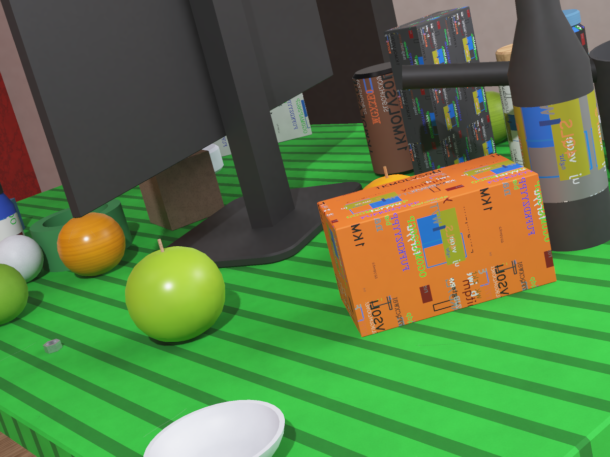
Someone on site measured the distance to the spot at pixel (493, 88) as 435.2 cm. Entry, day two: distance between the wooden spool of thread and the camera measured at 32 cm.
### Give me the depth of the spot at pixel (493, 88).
435.2 cm

